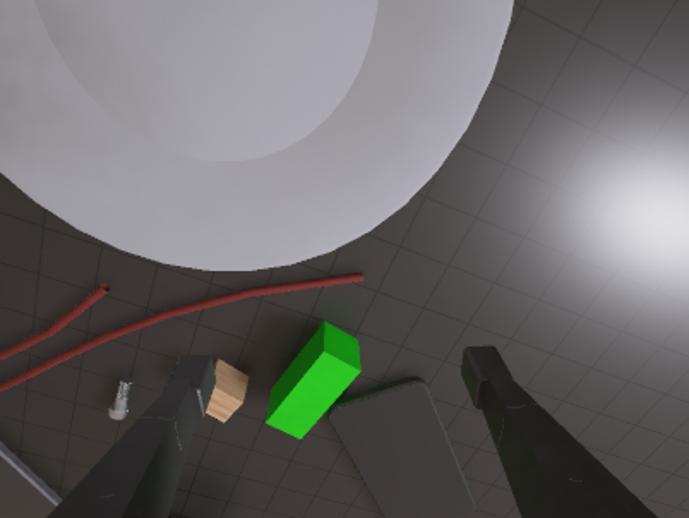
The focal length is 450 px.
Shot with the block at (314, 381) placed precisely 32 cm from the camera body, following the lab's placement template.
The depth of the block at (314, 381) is 32 cm.
